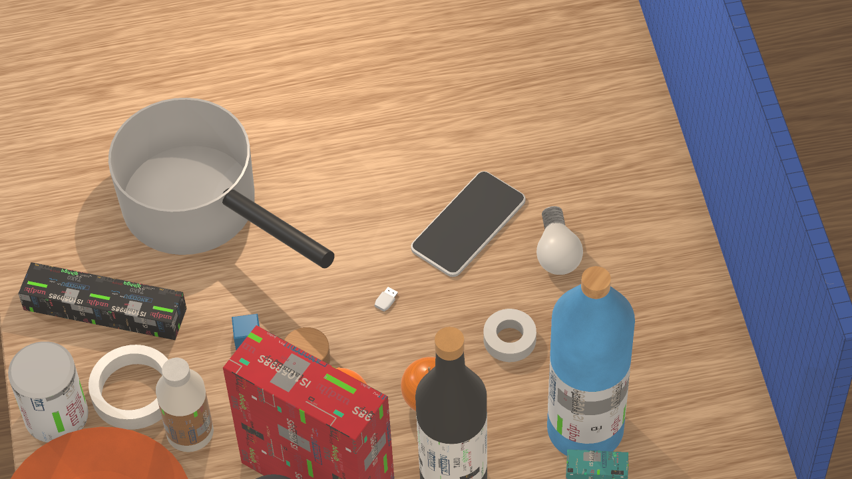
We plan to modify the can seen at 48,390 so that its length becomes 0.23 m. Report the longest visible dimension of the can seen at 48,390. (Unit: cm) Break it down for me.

Depth ~ 247.4 cm
Edges: (32, 344), (64, 433)
Size in the image = sqrt((64 - 32)**2 + (433 - 344)**2) = 95 px
Focal length ~ 2190 px
Physical size = depth * size in the image / focal length = 247.4 * 95 / 2190 = 10.7 cm
